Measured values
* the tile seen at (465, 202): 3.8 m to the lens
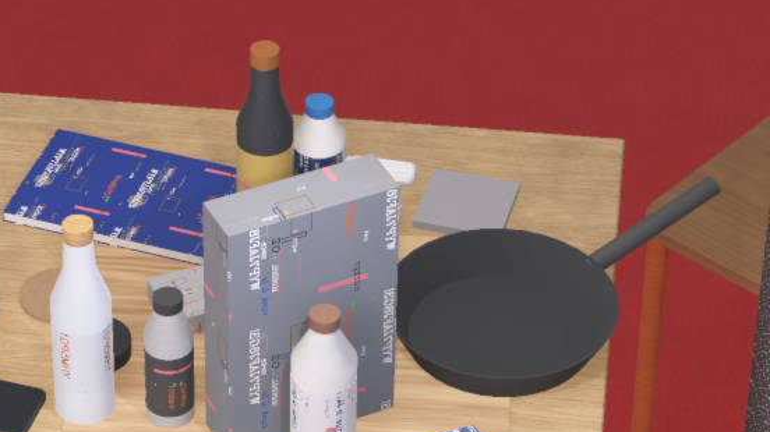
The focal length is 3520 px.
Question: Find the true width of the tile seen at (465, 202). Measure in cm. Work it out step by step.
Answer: Distance = 380.0 cm (your figure)
Opposite edges: (422, 197), (509, 213)
Apparent span = sqrt((509 - 422)**2 + (213 - 197)**2) = 88 px
True span = distance * apparent span / focal length = 380.0 * 88 / 3520 = 9.5 cm
